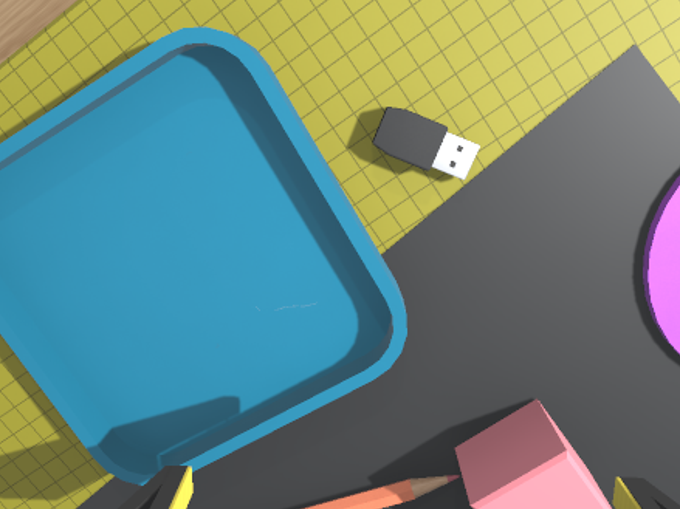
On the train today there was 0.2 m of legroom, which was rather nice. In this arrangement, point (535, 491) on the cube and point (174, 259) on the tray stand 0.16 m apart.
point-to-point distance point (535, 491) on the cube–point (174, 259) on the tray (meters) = 0.16
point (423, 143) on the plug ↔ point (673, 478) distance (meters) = 0.18
